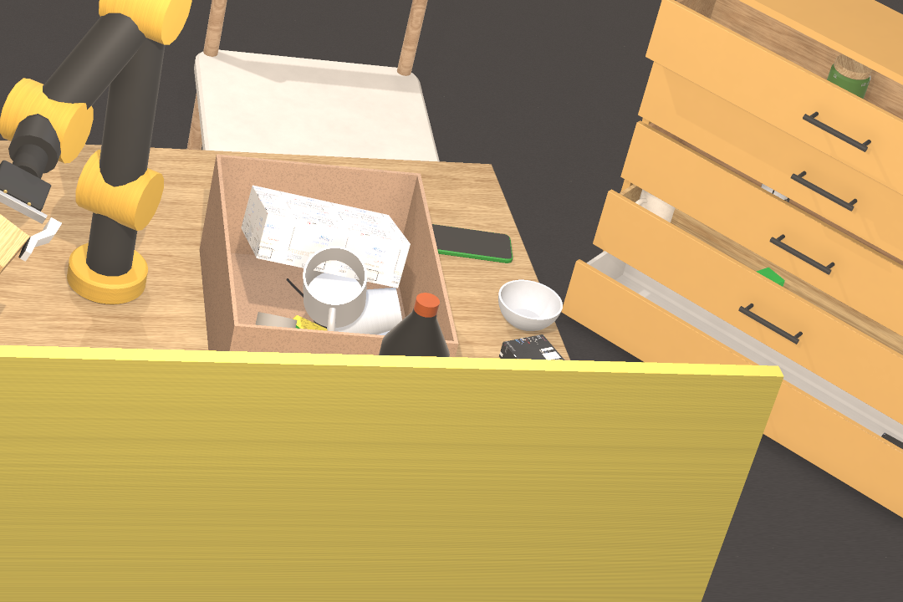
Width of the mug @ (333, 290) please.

0.09 m

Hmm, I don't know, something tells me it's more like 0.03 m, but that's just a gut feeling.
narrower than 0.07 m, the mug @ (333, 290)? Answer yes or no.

No

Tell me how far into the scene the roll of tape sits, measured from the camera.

3.22 m

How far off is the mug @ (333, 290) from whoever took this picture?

3.31 m

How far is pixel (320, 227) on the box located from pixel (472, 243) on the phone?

0.46 m

